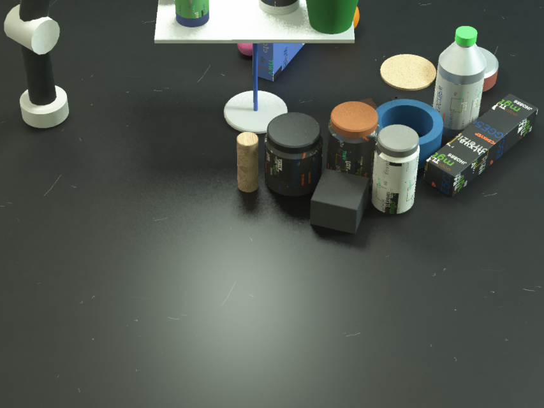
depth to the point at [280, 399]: 1.5 m.
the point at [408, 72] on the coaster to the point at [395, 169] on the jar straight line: 0.3 m.
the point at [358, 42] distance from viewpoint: 2 m.
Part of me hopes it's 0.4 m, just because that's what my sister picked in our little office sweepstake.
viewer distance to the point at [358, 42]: 2 m.
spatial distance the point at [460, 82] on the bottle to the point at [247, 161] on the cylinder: 0.3 m.
